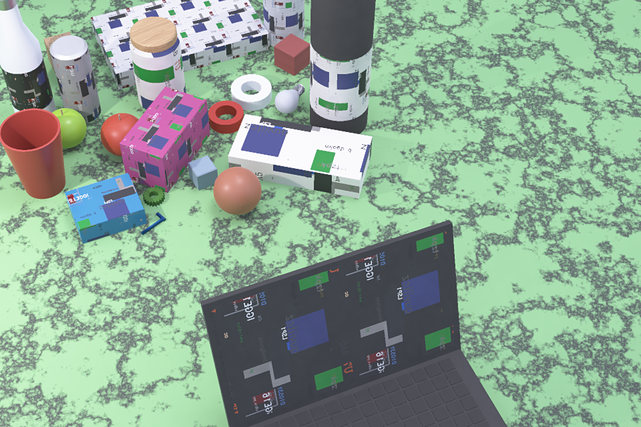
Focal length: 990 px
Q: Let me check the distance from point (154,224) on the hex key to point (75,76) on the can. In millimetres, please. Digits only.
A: 250
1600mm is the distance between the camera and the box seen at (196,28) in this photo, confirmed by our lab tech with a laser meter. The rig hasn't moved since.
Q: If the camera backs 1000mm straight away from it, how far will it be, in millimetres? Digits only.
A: 2600
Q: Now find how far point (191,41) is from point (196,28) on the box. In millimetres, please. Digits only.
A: 32
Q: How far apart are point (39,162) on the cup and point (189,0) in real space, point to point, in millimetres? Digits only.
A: 450
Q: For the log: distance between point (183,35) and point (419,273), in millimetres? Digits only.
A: 649
